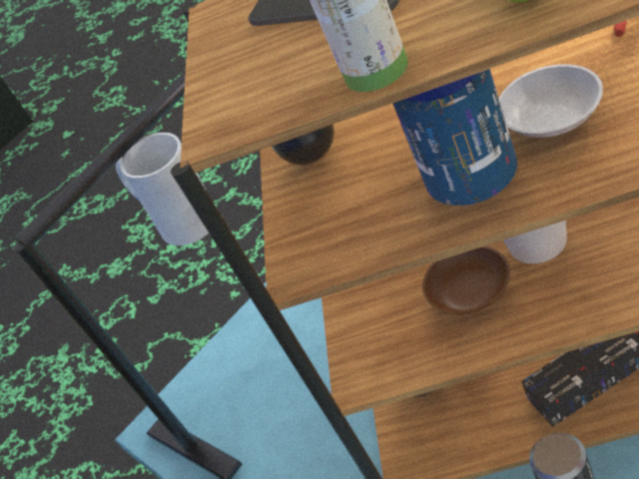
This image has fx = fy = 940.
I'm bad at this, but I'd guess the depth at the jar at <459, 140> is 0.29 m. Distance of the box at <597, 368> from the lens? 1.037 m.
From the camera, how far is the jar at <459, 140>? 0.781 m.
